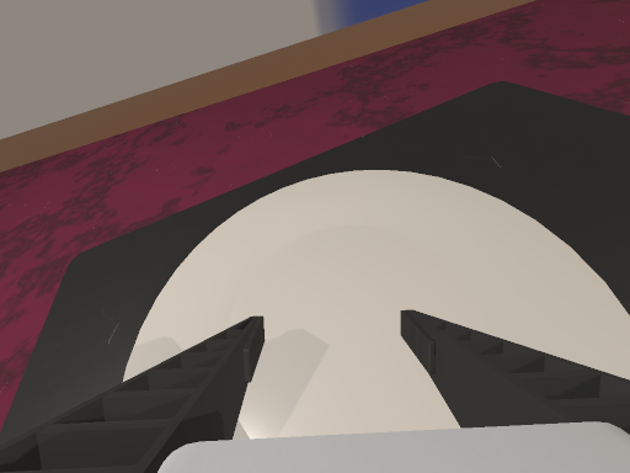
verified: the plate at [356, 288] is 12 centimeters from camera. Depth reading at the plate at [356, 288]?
12 centimeters
